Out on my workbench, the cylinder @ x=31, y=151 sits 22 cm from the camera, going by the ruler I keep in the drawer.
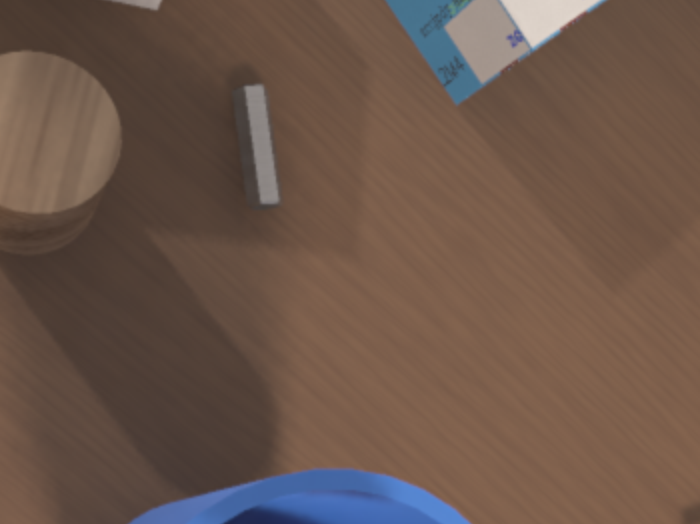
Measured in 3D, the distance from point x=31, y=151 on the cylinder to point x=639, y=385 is 20 cm.
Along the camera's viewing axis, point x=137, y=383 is 27 cm out.
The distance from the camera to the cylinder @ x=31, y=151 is 22 cm.
